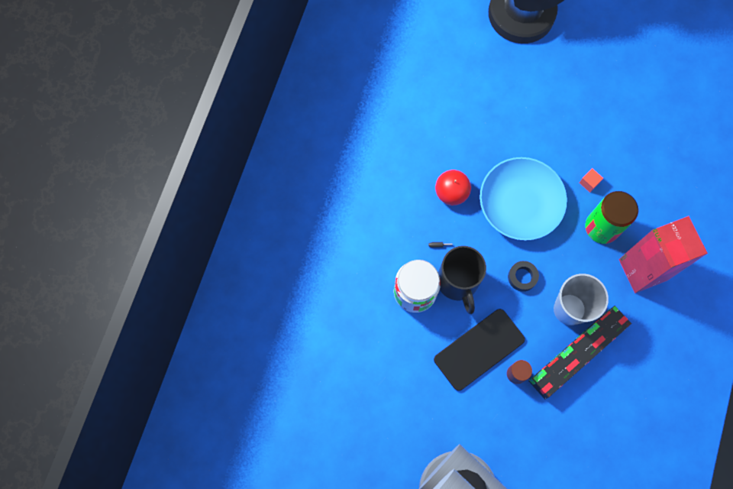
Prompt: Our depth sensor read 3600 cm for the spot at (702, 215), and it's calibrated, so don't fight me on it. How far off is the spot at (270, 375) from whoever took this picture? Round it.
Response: about 162 cm

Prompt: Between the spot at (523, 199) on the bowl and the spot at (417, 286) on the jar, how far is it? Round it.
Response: about 30 cm

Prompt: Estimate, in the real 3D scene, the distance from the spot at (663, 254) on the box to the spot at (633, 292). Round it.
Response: about 19 cm

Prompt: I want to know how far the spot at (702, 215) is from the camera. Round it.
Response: It looks closer to 171 cm, so I'd double-check that 3600 cm.

